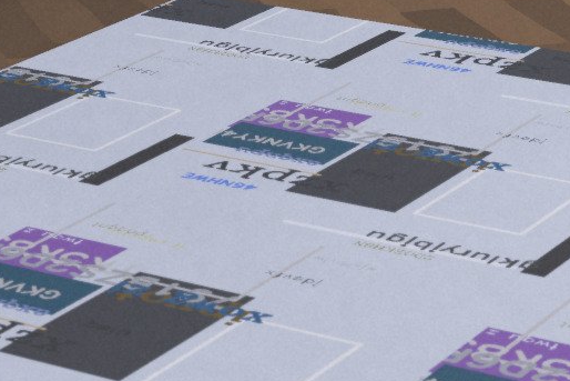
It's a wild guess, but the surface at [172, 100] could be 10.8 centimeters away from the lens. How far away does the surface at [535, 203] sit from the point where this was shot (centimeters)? It's 42.1 centimeters away.
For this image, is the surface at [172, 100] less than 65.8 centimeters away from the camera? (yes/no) yes
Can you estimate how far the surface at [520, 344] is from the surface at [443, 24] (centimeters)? I'd say 23.1 centimeters.
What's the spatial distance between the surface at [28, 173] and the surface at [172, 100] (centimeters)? Roughly 4.9 centimeters.
